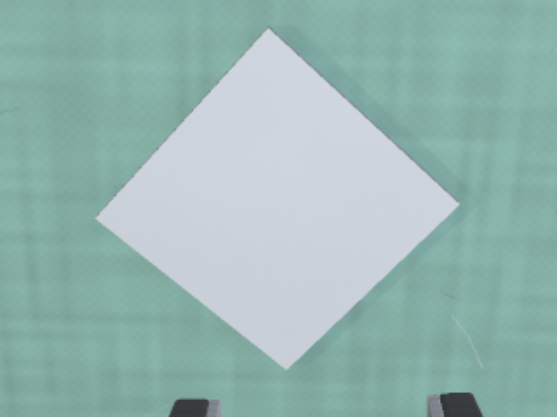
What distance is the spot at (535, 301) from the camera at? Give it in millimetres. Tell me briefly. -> I'd estimate 236 mm.
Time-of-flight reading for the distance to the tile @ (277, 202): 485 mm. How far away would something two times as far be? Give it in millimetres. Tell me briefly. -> That comes to 970 mm.
